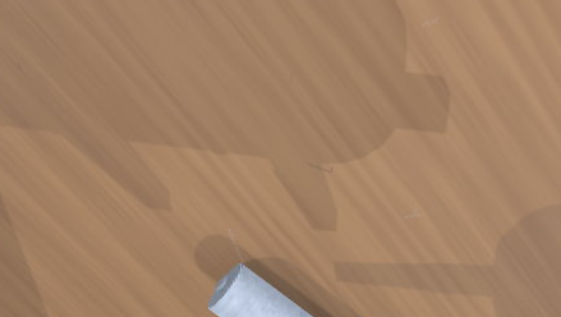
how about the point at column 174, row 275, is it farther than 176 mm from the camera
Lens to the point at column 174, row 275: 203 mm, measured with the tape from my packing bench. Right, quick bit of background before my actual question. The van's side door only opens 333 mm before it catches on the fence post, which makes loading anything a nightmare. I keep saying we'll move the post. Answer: yep
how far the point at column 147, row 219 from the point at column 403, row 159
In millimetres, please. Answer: I get 85 mm.
